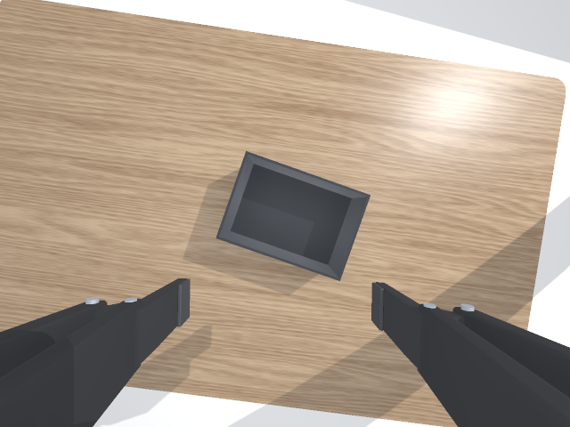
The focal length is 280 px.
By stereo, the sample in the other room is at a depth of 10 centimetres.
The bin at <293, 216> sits 32 centimetres from the camera.
